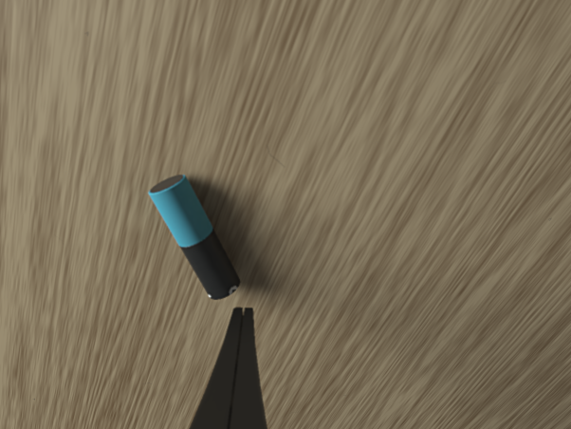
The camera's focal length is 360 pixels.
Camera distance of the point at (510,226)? 14.9 cm
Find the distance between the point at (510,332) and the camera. 17.6 cm
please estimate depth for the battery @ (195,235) 13.2 cm
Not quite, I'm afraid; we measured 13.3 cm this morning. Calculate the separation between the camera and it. 13.3 cm
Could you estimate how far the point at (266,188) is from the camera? 14 cm
